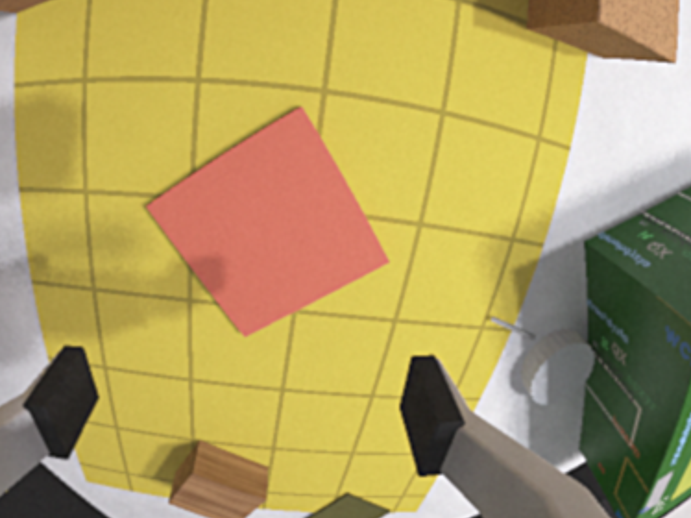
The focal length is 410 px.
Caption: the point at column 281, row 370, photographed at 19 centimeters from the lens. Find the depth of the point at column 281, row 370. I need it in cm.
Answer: 19 centimeters
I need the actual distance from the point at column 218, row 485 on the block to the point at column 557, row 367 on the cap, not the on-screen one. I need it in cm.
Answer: Around 19 centimeters
